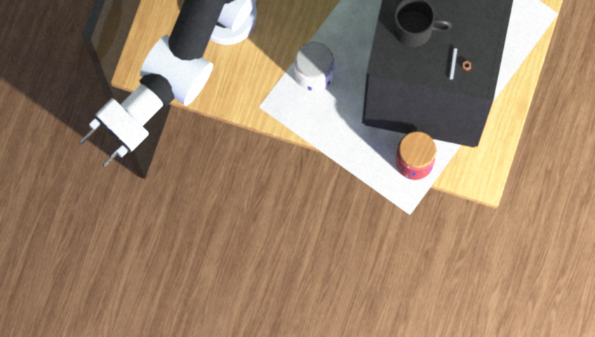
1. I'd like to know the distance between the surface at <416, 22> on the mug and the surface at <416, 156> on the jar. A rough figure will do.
About 0.4 meters
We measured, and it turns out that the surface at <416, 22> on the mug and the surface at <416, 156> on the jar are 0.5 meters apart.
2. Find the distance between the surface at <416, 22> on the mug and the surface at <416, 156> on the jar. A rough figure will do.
0.5 meters
